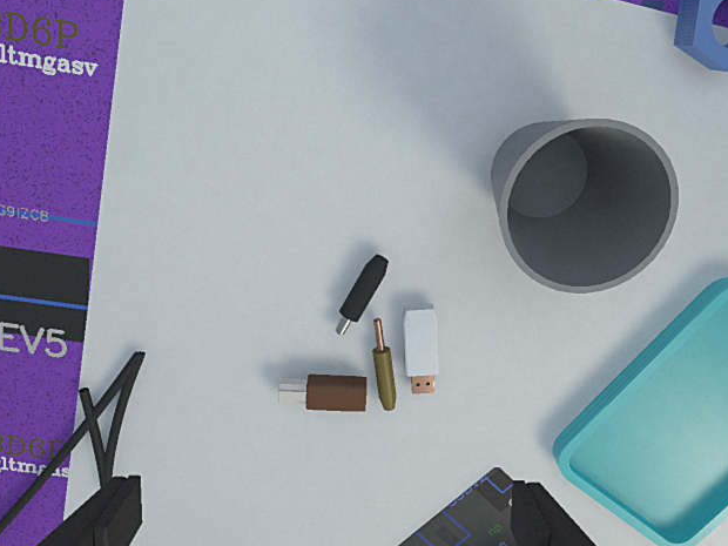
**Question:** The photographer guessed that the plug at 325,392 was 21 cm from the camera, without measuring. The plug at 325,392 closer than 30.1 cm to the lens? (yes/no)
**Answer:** no

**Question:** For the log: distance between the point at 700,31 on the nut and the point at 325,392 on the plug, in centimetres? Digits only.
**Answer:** 24.8

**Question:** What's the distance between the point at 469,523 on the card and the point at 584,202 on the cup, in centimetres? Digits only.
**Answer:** 20.1

